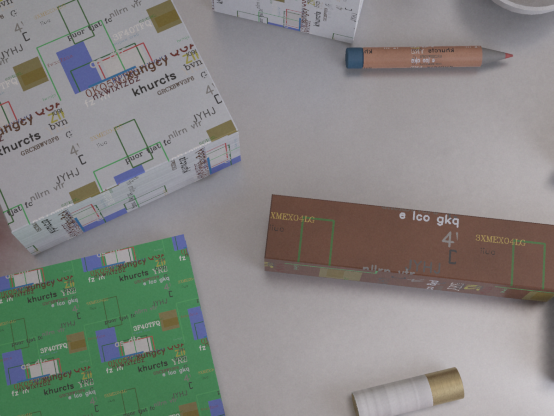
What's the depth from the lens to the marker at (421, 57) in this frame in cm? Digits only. 72.2
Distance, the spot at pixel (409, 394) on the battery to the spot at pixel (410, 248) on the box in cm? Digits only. 9.3
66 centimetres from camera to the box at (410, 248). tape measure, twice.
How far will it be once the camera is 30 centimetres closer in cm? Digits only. 36
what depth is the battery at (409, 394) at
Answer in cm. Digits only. 65
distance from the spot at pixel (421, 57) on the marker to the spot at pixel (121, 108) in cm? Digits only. 21.8
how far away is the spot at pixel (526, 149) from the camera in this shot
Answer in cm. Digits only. 72
